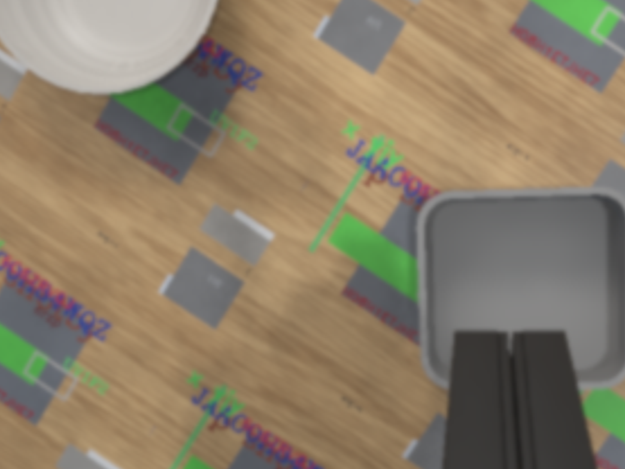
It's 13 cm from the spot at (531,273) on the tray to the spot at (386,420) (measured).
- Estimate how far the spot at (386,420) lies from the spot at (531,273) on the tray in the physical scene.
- 13 cm
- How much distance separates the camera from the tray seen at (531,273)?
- 41 cm
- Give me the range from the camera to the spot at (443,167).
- 43 cm
